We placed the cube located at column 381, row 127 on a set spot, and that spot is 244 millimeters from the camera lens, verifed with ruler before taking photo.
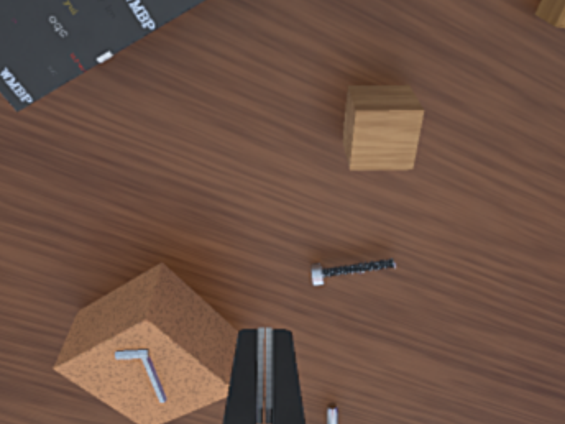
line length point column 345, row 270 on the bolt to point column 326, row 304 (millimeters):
45
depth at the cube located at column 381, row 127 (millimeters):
244
